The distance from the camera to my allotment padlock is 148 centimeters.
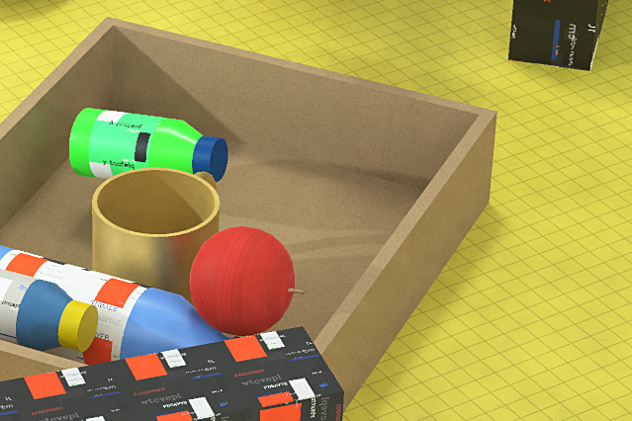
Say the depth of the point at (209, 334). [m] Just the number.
1.82

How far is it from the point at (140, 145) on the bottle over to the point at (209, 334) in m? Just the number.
0.19

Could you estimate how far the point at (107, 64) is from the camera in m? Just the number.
2.1

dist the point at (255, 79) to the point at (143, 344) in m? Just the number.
0.32

